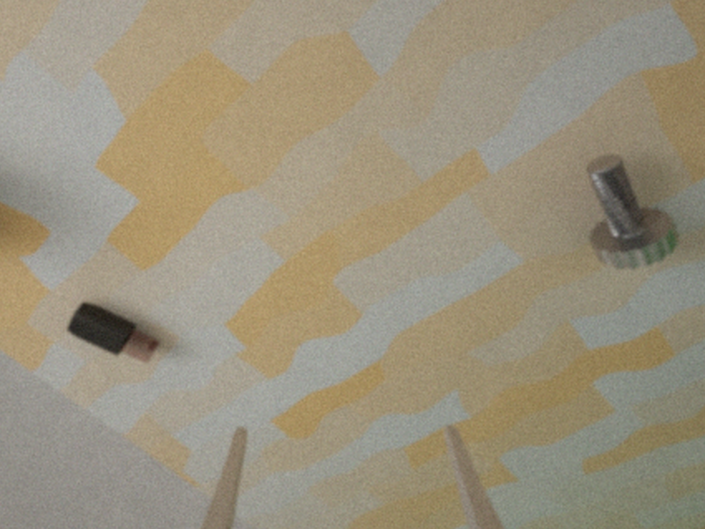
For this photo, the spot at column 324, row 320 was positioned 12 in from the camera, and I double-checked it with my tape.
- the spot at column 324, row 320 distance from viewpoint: 12 in
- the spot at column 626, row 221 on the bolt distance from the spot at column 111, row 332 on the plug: 12.5 in
